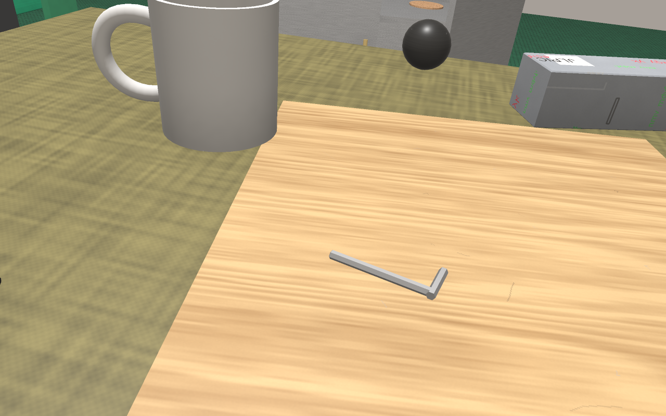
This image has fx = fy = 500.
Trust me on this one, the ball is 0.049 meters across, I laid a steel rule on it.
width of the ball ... 0.049 meters
